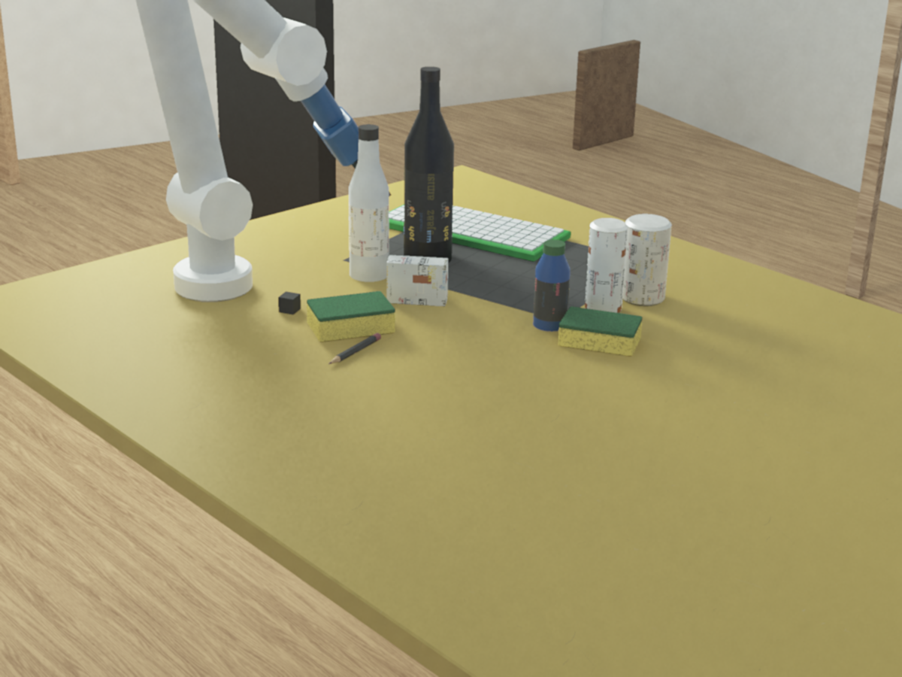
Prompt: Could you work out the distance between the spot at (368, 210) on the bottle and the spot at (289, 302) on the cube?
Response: approximately 0.6 ft

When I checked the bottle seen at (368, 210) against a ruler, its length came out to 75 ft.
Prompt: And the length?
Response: It looks closer to 0.8 ft, so I'd double-check that 75 ft.

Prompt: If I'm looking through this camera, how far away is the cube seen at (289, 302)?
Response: approximately 6.4 ft

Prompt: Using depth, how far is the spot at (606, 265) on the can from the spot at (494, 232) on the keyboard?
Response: approximately 1.1 ft

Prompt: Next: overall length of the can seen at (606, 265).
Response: approximately 0.4 ft

